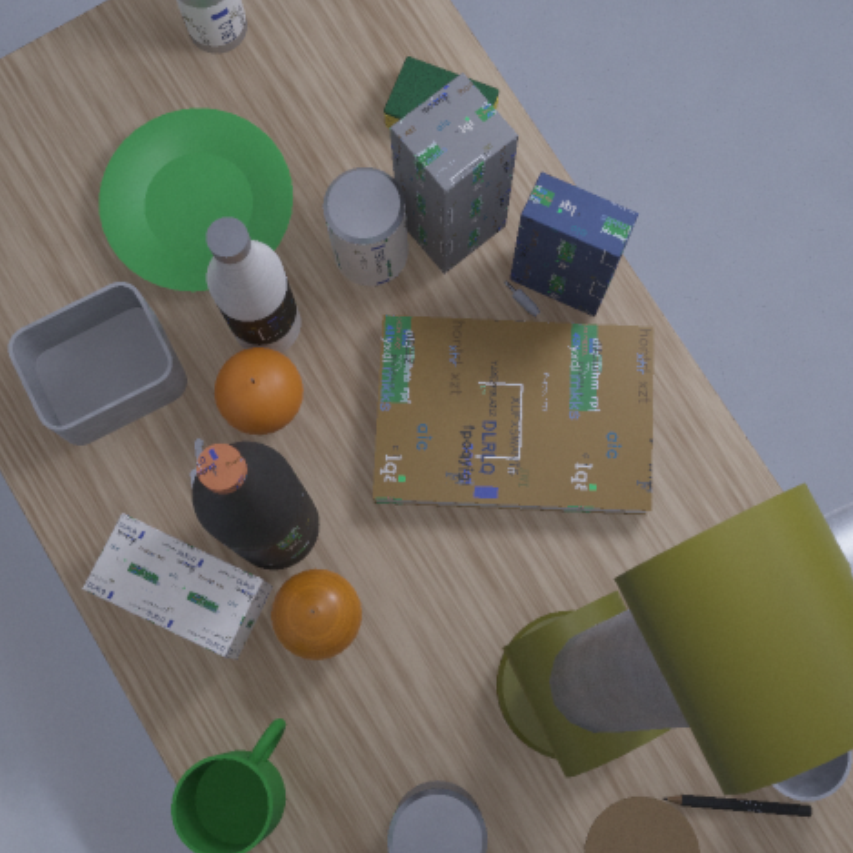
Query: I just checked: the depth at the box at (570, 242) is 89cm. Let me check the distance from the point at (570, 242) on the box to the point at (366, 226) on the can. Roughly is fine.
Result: 14cm
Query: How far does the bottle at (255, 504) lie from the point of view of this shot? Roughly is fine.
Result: 79cm
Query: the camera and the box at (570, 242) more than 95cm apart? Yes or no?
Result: no
